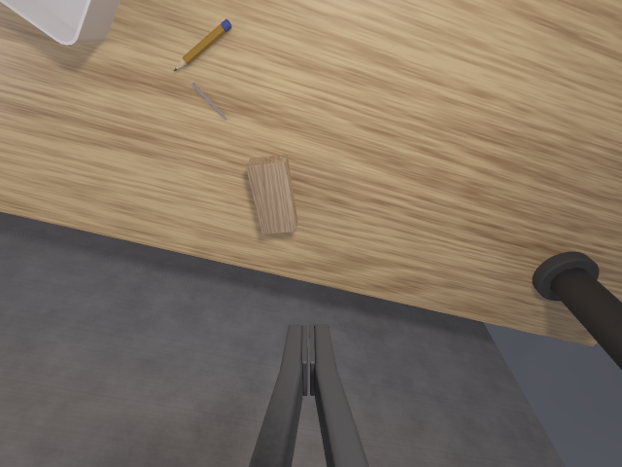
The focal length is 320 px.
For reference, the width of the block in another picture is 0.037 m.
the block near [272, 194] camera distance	0.424 m
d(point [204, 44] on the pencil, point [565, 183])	0.5 m
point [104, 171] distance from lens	0.447 m
